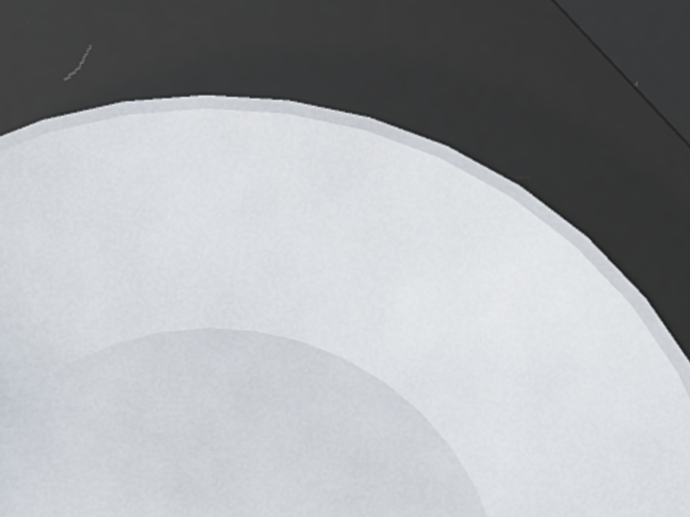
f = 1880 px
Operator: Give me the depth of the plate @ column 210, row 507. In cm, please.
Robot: ~33.3 cm
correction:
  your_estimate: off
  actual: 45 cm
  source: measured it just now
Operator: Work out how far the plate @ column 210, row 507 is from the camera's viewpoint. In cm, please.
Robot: 45 cm
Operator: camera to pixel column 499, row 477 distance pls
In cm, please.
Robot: ~45.7 cm
